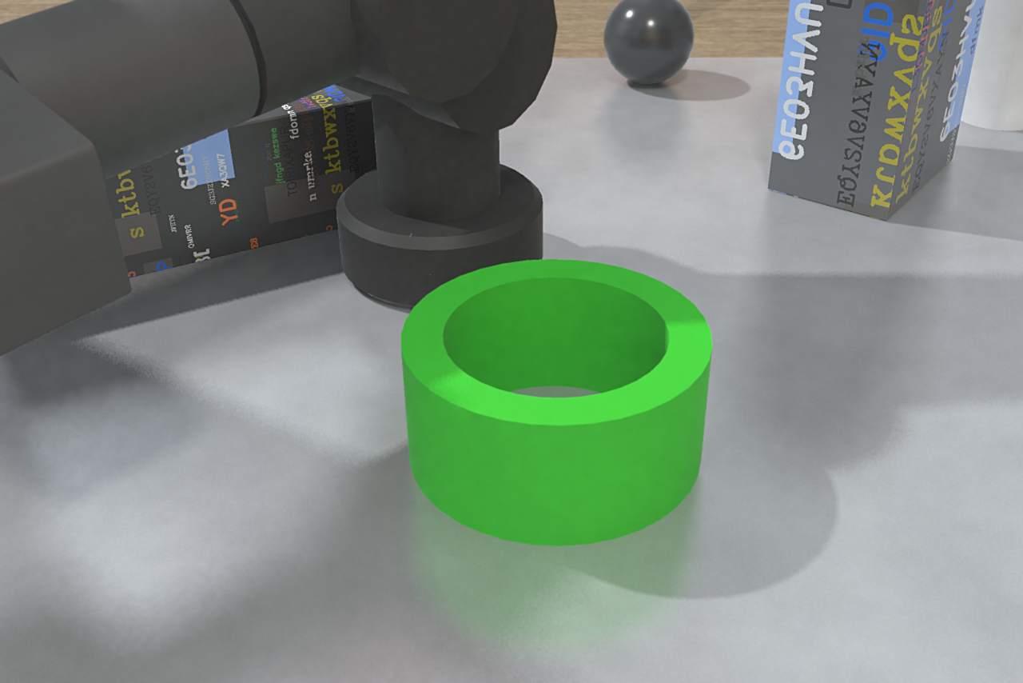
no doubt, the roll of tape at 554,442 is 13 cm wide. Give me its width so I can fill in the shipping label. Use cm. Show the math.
True size: about 13.0 cm (your figure)
There's nothing to calculate: the width is 13.0 cm.
